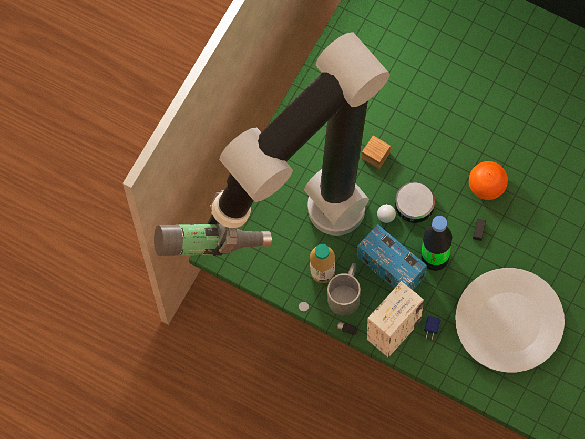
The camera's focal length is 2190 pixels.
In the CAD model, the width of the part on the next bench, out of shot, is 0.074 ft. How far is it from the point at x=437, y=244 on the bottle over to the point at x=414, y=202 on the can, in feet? 0.6
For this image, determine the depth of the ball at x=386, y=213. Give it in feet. 15.4
